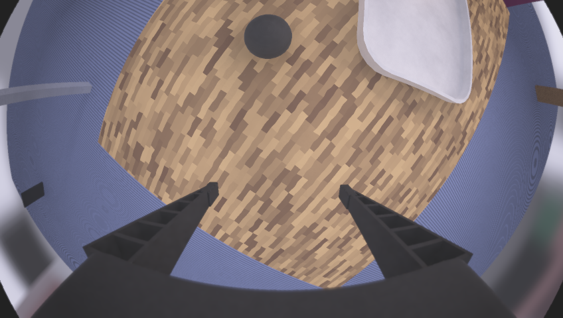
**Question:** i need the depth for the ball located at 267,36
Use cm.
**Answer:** 17 cm

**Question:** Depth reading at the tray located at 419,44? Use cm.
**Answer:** 21.1 cm

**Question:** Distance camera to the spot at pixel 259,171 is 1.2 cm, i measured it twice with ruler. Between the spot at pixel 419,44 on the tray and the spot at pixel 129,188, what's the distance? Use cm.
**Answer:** 145.7 cm

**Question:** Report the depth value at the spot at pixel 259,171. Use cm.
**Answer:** It looks closer to 27.2 cm, so I'd double-check that 1.2 cm.

